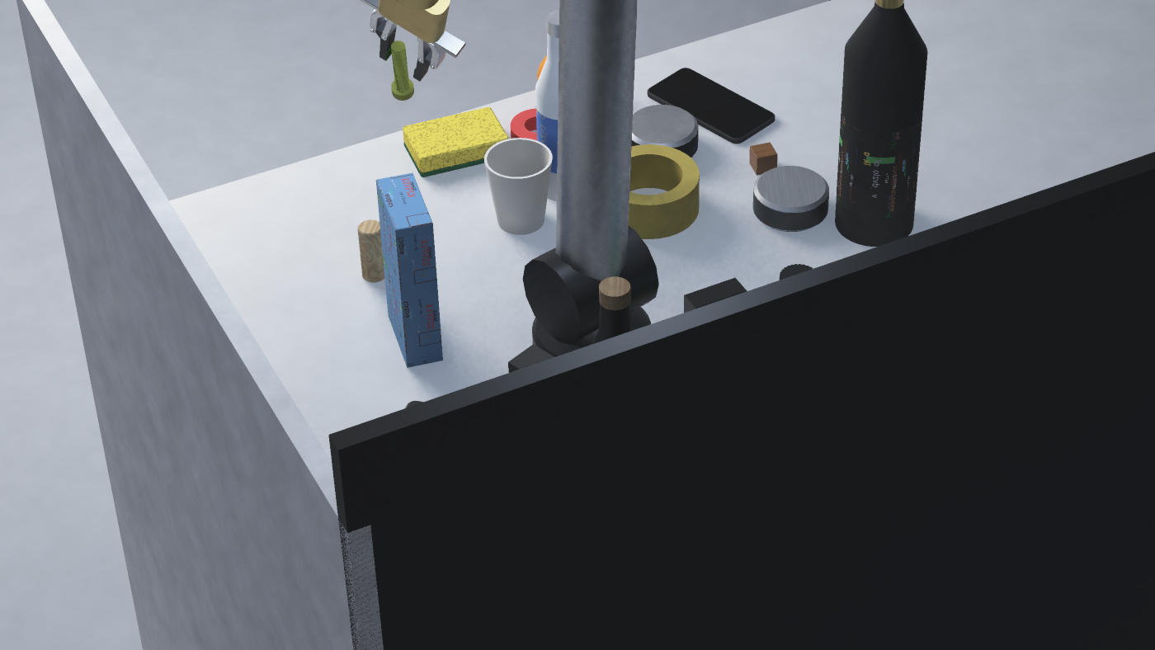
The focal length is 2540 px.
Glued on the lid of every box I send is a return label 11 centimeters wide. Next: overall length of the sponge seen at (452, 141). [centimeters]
~12 centimeters

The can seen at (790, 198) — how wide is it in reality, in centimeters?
~8 centimeters

